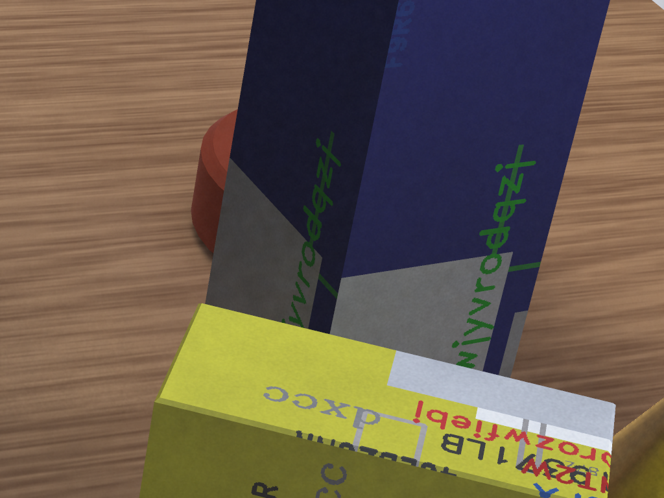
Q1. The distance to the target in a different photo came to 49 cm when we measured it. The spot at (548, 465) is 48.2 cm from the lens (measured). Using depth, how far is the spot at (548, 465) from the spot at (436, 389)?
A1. 3.6 cm.

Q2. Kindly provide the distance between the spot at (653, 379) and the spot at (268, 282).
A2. 24.9 cm.

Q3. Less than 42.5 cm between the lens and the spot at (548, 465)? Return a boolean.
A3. False

